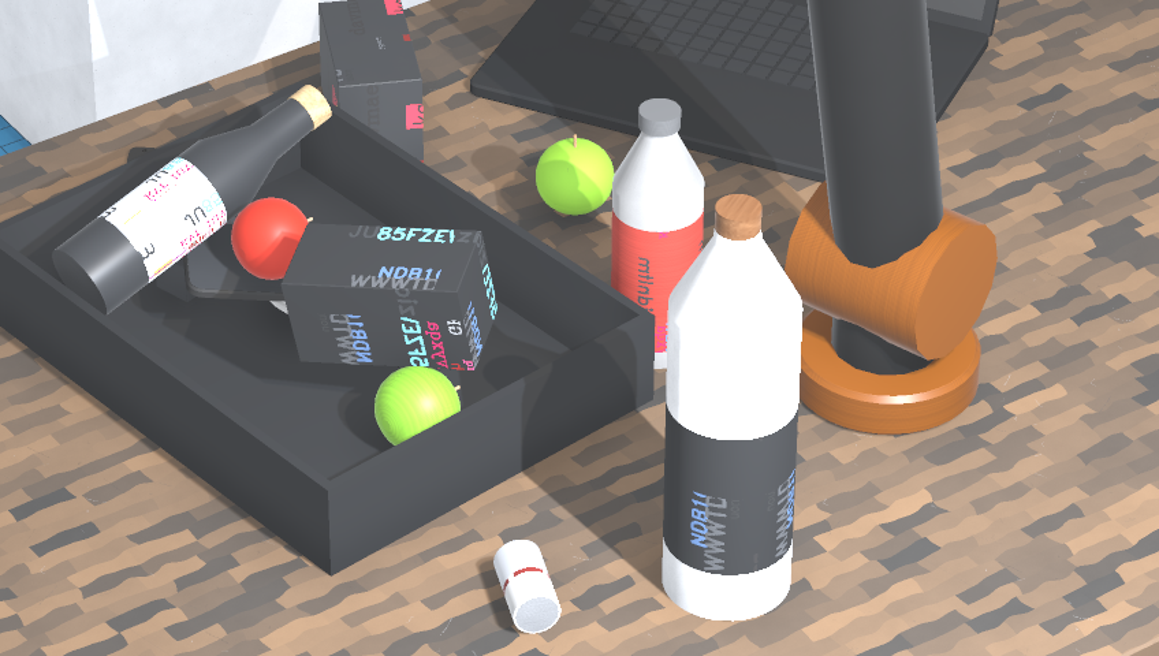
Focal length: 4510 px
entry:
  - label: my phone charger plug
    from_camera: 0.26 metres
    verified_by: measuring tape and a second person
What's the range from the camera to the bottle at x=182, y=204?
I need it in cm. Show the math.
True size ≈ 23.6 cm
Endpoints: (71, 289), (323, 96)
Size in the image = √((323 - 71)² + (289 - 96)²) = 317 px
Distance from the camera = focal length · true size / size in the image = 4510 · 23.6 / 317 = 335.8 cm
